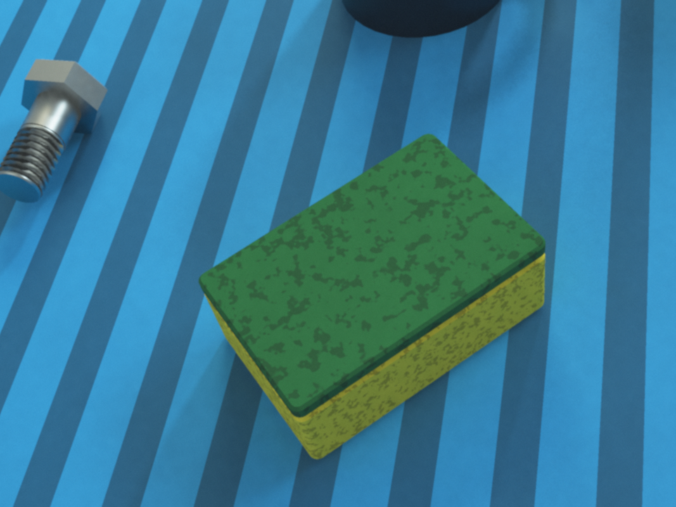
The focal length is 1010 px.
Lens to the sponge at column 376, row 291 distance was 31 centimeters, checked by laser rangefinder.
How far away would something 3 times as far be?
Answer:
That would be 93 centimeters.
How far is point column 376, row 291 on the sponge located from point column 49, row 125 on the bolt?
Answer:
It comes to 16.5 centimeters.
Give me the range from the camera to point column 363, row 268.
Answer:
Depth: 31.6 centimeters.
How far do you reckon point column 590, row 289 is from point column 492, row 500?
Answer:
Straight line: 8.2 centimeters.
